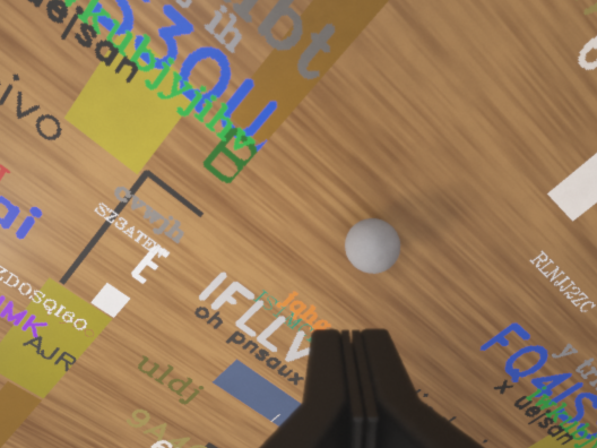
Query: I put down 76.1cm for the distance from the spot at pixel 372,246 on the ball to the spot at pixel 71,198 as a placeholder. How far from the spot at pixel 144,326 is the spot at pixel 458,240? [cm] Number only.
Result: 17.9
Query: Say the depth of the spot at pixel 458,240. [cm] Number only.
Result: 18.4
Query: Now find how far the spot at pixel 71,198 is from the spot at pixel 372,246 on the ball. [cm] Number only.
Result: 14.9
